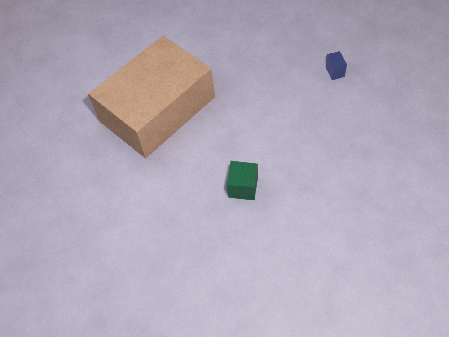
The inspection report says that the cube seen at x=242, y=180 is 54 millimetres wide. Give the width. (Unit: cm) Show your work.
Real size = 5.4 cm, as given
No estimate is needed, so the answer is 5.4 cm.
